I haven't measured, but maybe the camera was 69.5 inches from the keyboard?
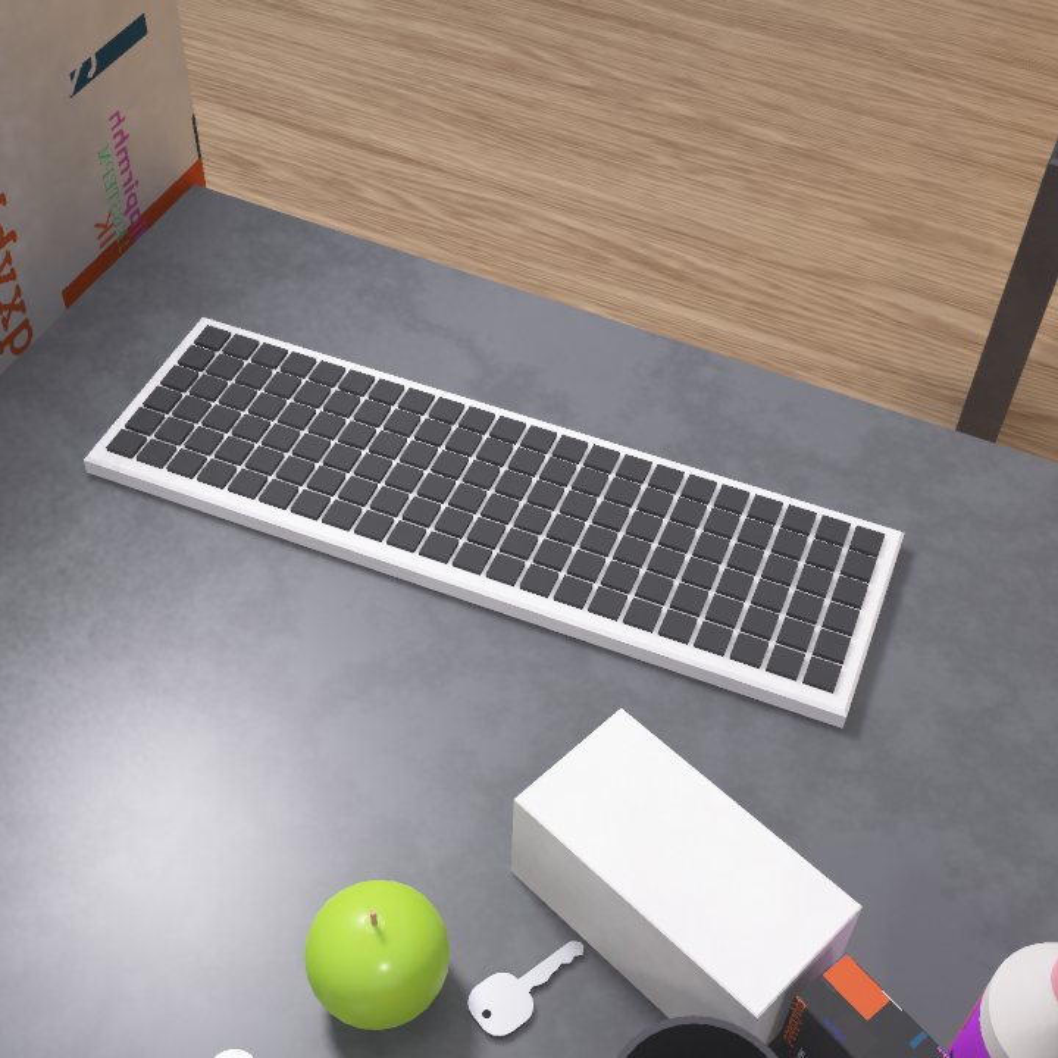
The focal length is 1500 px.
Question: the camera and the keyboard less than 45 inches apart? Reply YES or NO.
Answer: YES

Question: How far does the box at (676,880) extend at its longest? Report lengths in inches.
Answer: 5.4 inches

